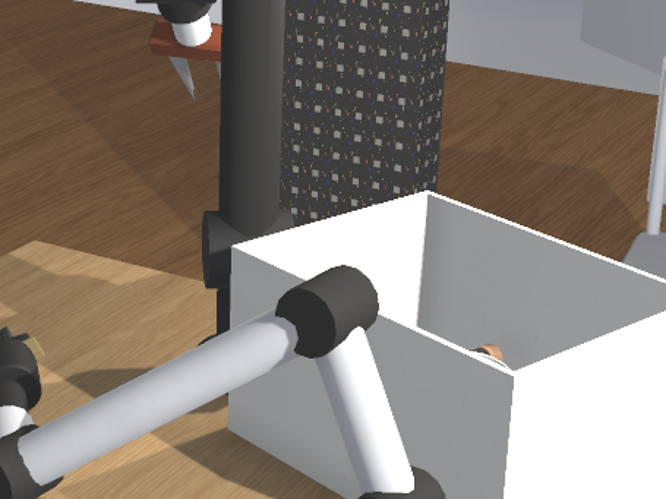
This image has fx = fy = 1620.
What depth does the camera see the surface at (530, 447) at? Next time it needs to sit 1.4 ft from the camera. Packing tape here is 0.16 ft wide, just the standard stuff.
around 4.9 ft
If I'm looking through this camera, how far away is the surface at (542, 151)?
around 18.1 ft
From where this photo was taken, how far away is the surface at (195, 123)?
around 18.6 ft
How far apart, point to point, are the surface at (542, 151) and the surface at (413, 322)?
around 11.9 ft
